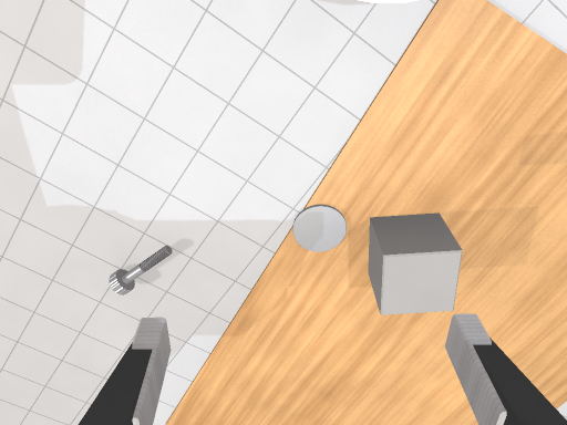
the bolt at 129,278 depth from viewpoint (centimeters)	22.4
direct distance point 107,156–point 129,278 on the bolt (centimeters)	6
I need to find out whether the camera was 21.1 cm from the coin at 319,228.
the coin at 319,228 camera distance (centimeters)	21.8
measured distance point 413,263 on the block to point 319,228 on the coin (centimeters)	4.7
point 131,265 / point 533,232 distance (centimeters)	19.5
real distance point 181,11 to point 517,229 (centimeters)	17.8
